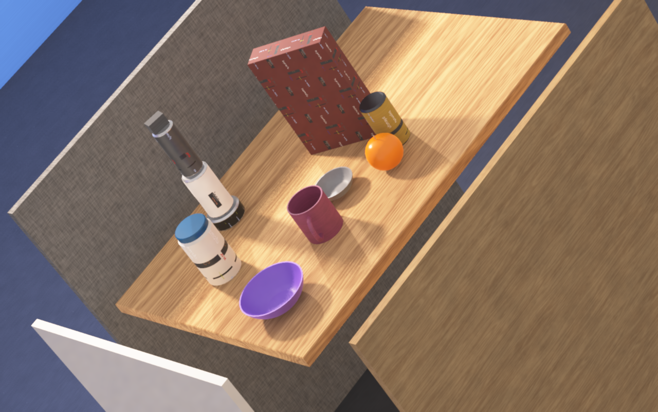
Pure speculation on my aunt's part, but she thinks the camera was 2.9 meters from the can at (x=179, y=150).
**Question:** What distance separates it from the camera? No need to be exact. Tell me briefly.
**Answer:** 4.5 meters from the camera.

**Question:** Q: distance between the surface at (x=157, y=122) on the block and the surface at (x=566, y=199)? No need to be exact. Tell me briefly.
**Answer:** The distance is about 0.9 meters.

